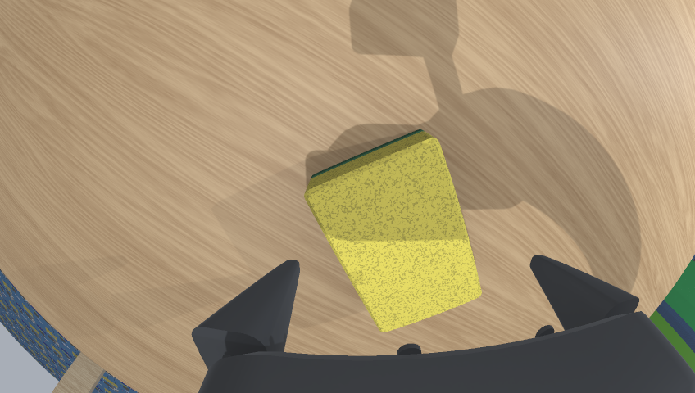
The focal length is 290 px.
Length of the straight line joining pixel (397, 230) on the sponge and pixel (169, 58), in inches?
6.3
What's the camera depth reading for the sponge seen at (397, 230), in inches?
5.5
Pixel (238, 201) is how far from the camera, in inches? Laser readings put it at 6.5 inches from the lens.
6.5
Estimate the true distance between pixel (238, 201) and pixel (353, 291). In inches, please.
3.7
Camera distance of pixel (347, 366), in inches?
1.8
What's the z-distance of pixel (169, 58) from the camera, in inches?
5.2
